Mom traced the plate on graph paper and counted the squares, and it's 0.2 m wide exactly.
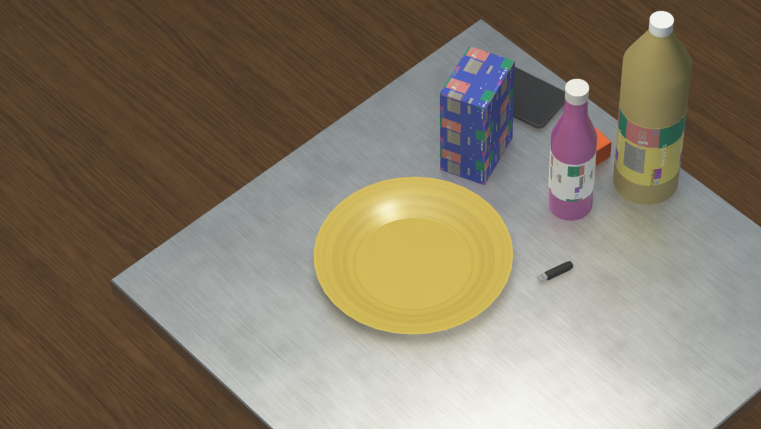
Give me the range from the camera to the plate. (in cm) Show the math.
True span ≈ 20.0 cm (your figure)
Edges: (313, 255), (512, 255)
Span in pixels = 512 - 313 = 199 px
Focal length ≈ 2280 px
Depth = focal length · true span / span in pixels = 2280 · 20.0 / 199 = 229.1 cm
